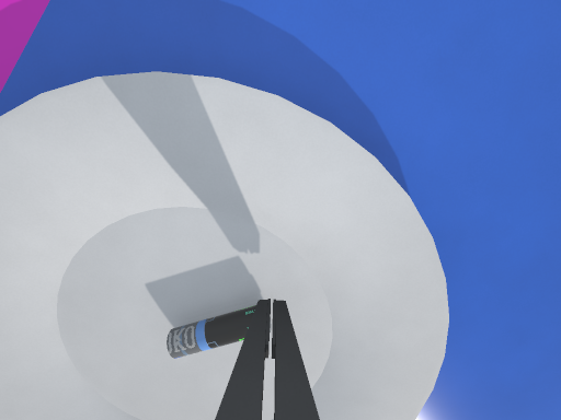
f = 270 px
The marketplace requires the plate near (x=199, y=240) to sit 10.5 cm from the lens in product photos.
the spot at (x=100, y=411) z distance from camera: 15.7 cm
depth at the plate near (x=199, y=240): 12.7 cm
